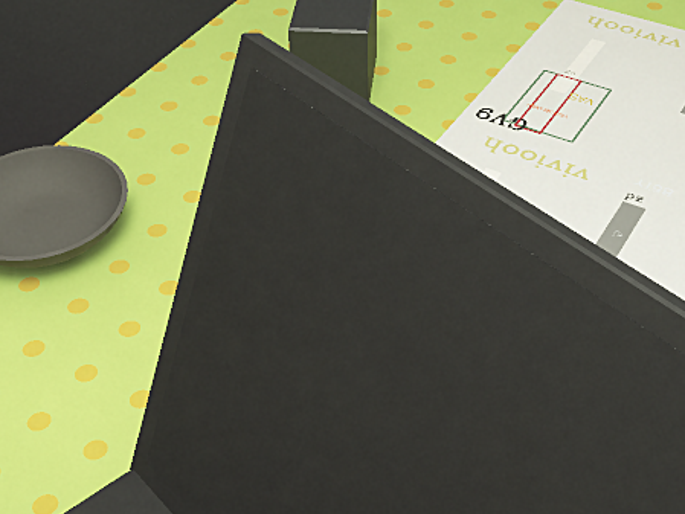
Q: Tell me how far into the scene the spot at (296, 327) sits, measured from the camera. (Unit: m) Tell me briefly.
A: About 0.352 m.
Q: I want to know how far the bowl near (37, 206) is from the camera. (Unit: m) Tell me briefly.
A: 0.571 m or so.
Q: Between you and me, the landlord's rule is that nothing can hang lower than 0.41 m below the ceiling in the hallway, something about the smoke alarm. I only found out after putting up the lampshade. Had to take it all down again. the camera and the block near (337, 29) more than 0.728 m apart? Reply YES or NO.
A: NO
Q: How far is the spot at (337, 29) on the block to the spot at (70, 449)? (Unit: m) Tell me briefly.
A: Somewhere around 0.281 m.
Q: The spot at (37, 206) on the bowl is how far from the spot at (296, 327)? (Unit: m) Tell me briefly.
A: I'd say 0.271 m.
